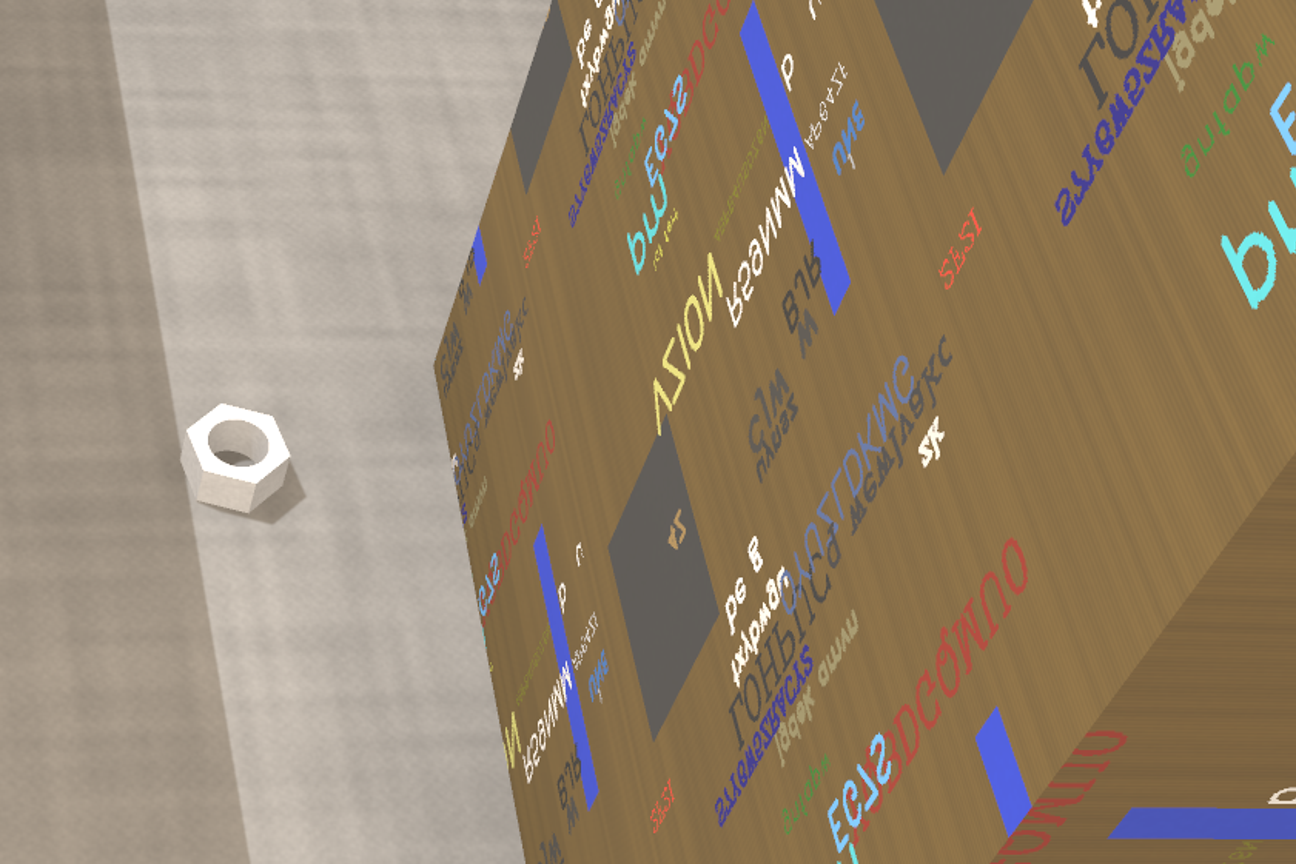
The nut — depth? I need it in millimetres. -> 343 millimetres
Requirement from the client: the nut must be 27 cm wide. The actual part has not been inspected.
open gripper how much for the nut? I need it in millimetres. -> 14 millimetres
